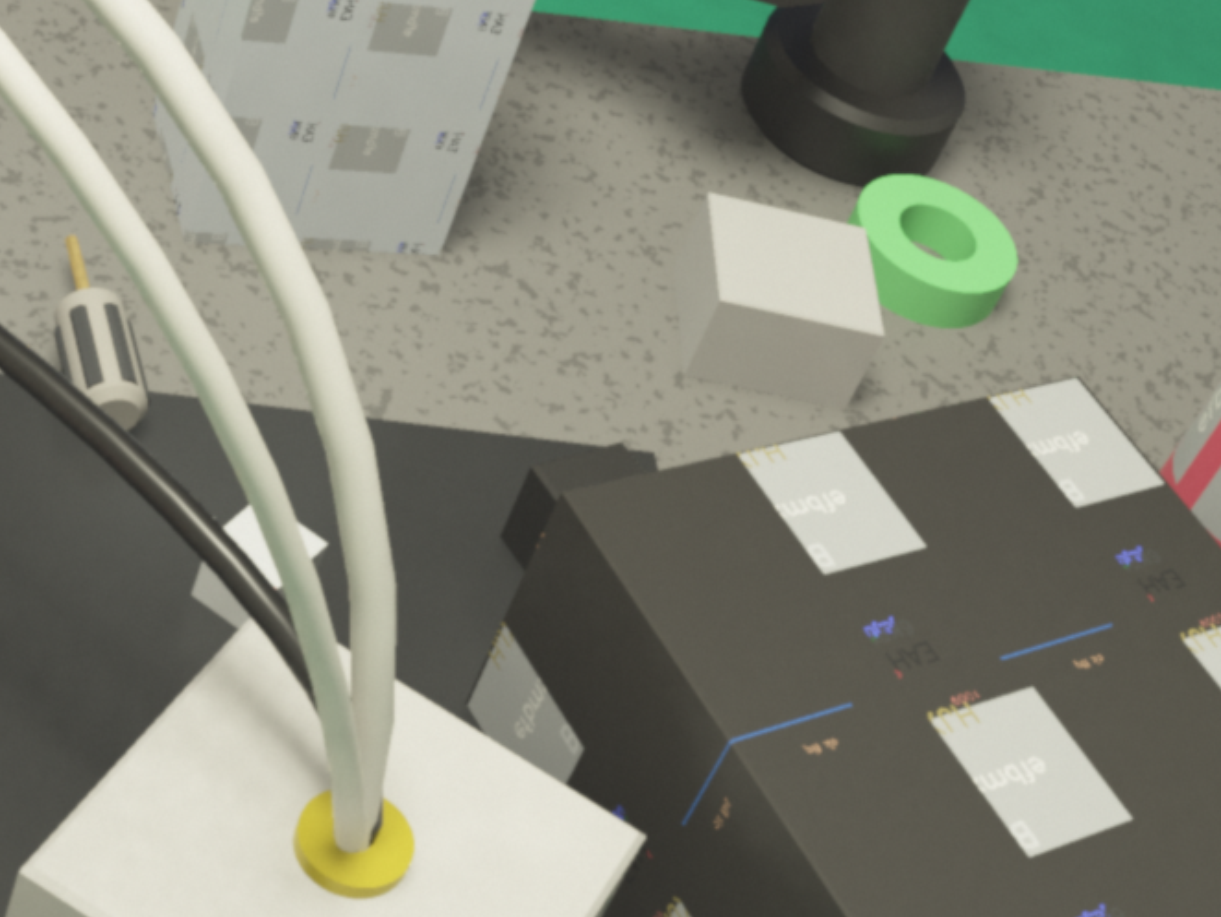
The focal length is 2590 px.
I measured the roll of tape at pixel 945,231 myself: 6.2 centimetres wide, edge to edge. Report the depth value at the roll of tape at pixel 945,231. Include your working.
True span ≈ 6.2 cm (as stated)
Edge pixels: (853, 214), (1001, 288)
Span in the image = √((1001 - 853)² + (288 - 214)²) = 165 px
Distance from the camera = focal length · true span / span in the image = 2590 · 6.2 / 165 = 97.3 cm
